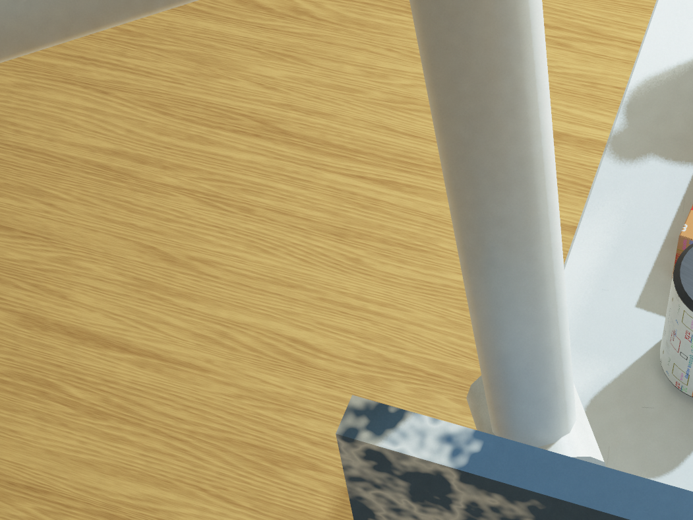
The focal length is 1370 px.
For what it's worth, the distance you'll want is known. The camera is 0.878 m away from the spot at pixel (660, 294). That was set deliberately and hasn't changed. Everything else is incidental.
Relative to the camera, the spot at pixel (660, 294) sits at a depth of 0.878 m.
